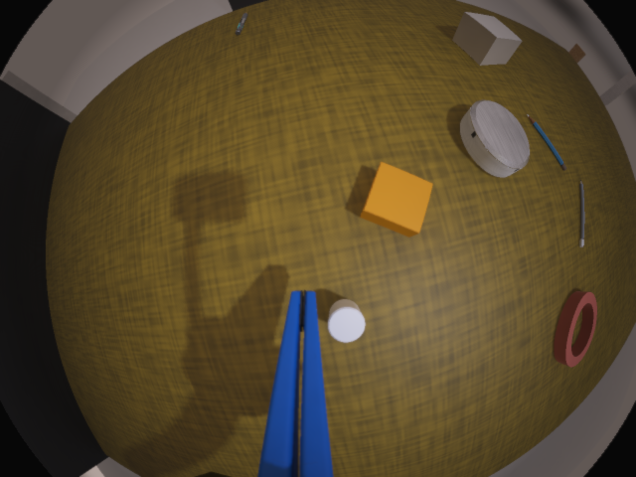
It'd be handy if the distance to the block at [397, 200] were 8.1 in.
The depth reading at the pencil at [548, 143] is 6.8 in.
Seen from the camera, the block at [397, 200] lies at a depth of 6.3 in.
